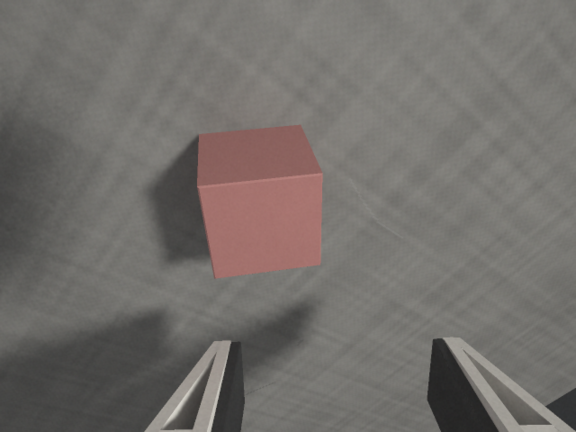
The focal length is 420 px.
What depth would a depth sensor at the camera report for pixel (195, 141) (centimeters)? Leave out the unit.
10.3
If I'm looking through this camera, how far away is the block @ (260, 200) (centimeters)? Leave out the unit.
8.6
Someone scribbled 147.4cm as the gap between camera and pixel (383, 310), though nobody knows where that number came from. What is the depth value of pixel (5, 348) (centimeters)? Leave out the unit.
13.3
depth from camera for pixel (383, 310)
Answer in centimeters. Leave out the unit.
15.2
